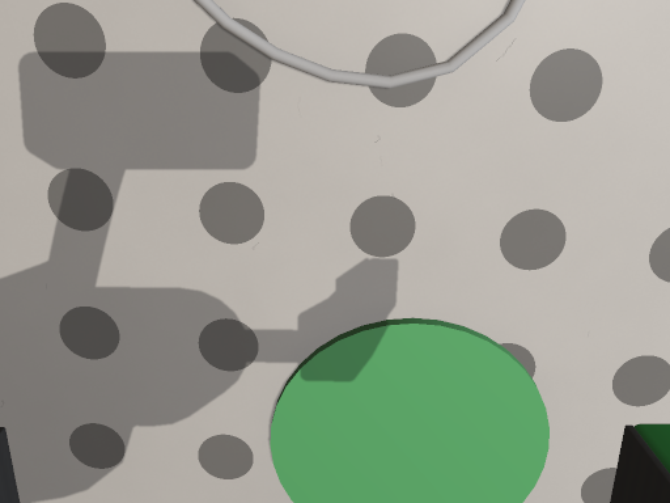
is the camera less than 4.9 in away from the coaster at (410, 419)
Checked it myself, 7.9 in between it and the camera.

no

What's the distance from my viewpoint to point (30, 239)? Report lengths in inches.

7.3

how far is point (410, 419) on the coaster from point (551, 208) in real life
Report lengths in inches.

3.1

